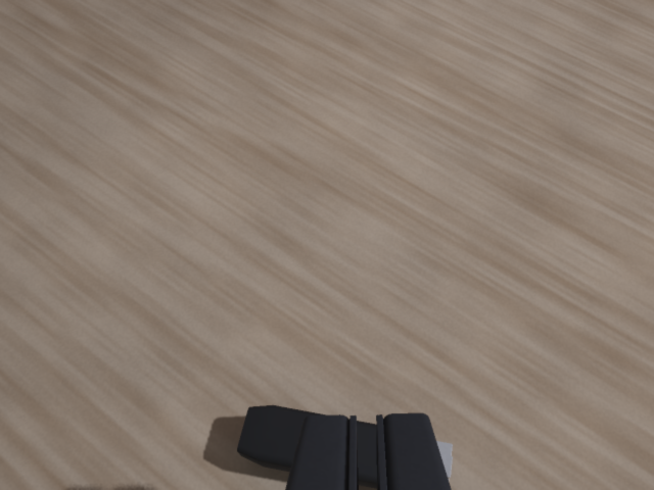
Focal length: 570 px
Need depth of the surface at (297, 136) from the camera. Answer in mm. 204 mm
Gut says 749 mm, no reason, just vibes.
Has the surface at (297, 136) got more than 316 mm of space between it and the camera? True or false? False
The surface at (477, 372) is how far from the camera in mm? 160 mm
